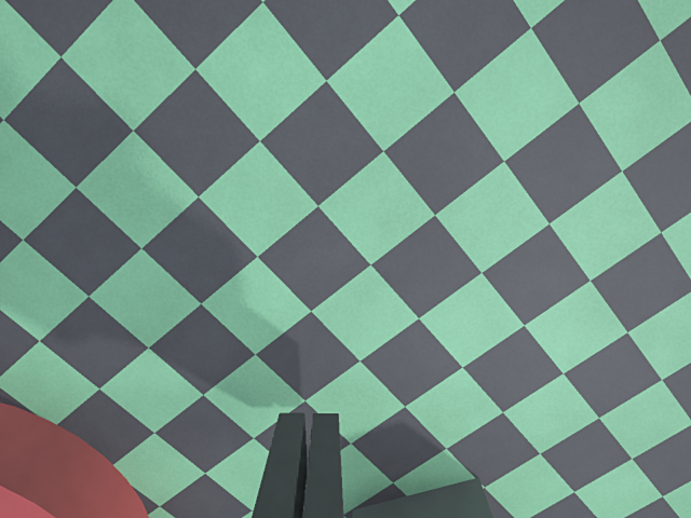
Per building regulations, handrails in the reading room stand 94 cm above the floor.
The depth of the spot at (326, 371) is 14 cm.
